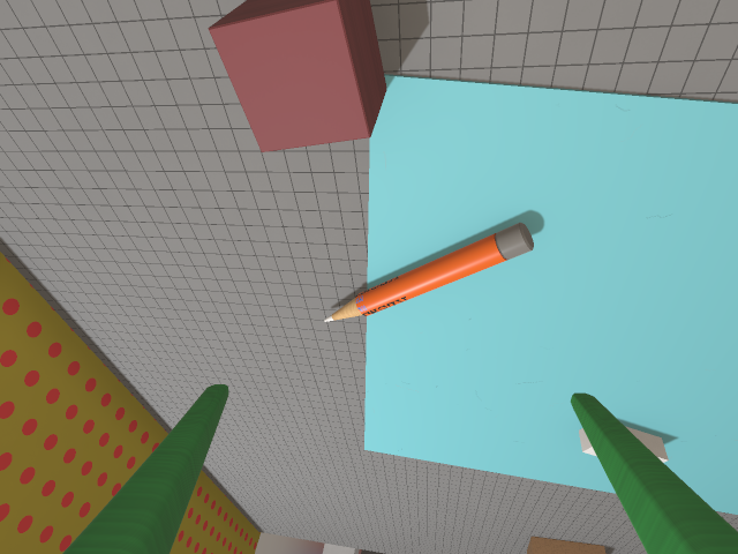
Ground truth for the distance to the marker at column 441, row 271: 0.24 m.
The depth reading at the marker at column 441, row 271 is 0.24 m.
